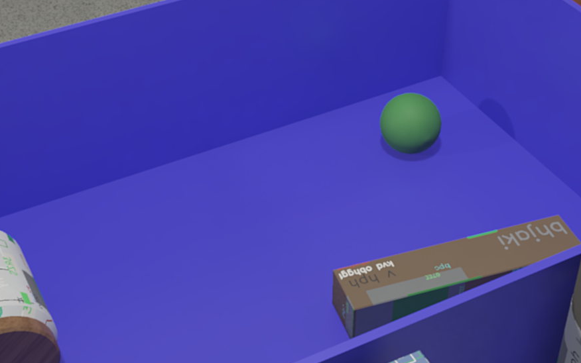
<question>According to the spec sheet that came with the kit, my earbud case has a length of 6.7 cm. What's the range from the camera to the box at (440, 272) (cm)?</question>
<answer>78 cm</answer>
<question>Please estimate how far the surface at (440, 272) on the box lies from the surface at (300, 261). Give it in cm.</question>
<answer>12 cm</answer>
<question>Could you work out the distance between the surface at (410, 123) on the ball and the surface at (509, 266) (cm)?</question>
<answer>18 cm</answer>
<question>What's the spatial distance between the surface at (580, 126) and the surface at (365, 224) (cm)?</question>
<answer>20 cm</answer>
